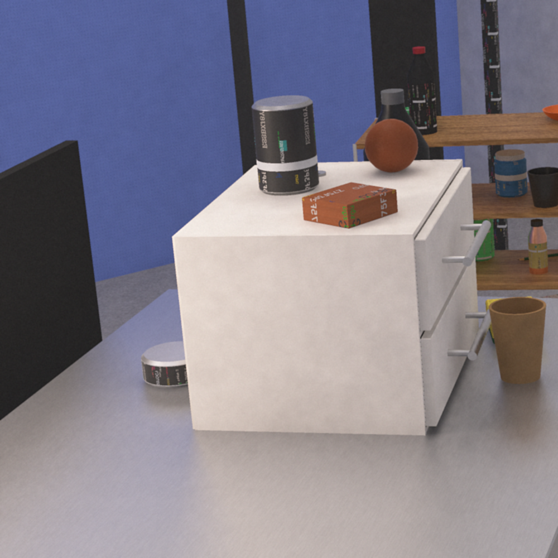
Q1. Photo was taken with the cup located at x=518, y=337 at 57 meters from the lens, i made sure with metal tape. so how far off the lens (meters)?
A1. 57 meters can't be right. It looks like about 1.9 meters.

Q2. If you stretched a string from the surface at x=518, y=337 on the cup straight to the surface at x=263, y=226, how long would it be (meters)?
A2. 0.34 meters.

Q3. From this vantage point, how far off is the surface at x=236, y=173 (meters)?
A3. 5.75 meters.

